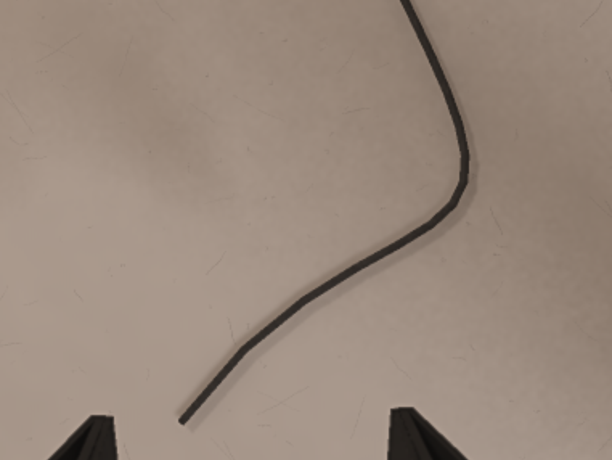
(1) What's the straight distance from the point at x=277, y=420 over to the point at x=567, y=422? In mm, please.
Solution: 108mm
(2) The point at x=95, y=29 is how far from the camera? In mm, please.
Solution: 232mm
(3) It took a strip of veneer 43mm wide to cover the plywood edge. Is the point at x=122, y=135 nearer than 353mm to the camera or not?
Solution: yep
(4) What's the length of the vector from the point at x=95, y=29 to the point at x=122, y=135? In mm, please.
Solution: 47mm
